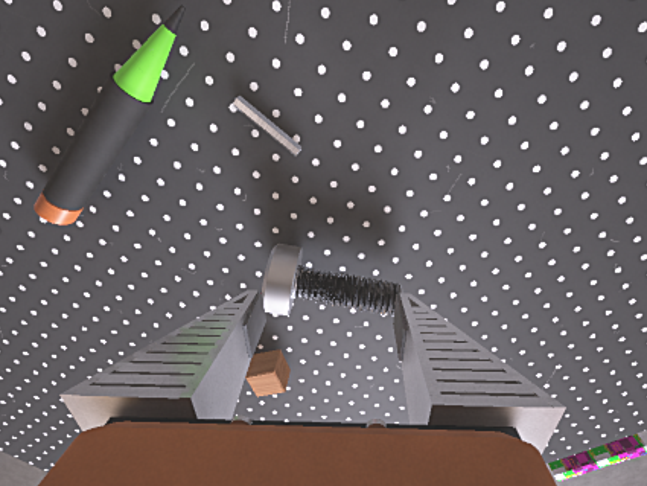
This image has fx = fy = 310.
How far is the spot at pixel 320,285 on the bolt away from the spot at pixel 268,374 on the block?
Approximately 81 mm
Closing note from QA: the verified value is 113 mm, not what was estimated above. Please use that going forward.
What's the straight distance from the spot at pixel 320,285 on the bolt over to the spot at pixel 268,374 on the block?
113 mm
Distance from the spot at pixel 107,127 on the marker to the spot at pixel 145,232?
Approximately 86 mm
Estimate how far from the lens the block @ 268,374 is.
Approximately 286 mm
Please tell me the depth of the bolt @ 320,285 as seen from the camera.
Approximately 234 mm
